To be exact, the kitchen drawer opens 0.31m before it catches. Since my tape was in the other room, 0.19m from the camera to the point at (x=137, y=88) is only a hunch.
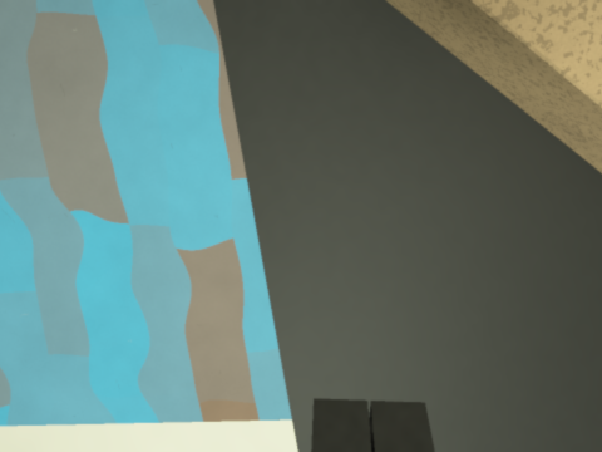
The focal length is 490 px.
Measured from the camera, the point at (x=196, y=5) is 0.22m away.
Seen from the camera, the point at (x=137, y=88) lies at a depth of 0.23m.
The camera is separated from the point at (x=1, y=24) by 0.23m.
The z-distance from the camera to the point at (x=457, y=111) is 0.22m.
